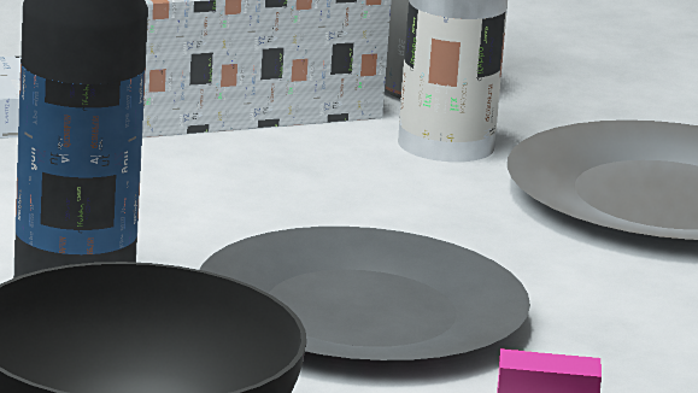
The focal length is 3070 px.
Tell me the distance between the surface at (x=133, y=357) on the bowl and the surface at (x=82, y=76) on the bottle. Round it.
0.2 m

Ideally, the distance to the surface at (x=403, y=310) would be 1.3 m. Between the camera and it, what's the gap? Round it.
1.9 m

